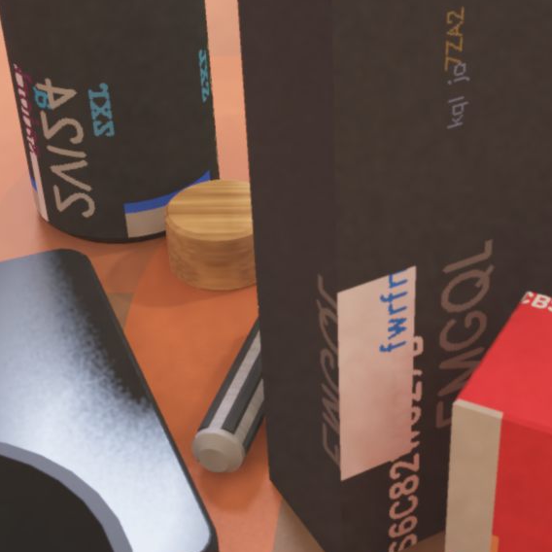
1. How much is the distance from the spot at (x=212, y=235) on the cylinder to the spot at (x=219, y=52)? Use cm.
18.3
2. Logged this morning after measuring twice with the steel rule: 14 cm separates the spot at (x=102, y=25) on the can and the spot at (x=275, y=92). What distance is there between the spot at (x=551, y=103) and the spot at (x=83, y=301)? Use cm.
17.6
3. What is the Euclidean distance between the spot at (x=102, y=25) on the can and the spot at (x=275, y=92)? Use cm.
14
